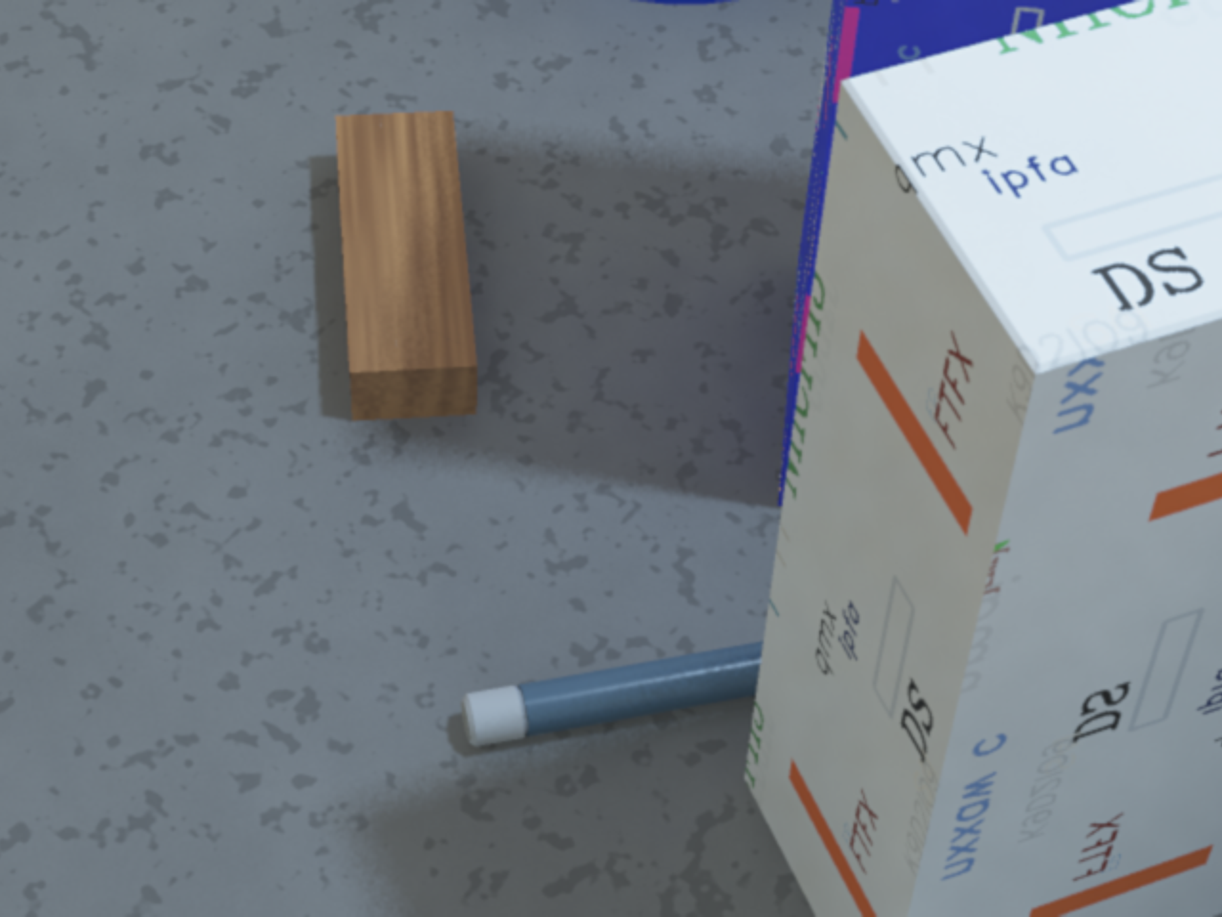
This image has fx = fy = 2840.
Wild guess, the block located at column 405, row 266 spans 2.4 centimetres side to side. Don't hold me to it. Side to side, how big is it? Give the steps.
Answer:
Distance ≈ 60.3 cm
Edge pixels: (345, 268), (467, 261)
Span in pixels = √((467 - 345)² + (268 - 261)²) = 122 px
Actual span = distance × span in pixels / focal length = 60.3 × 122 / 2840 = 2.6 cm
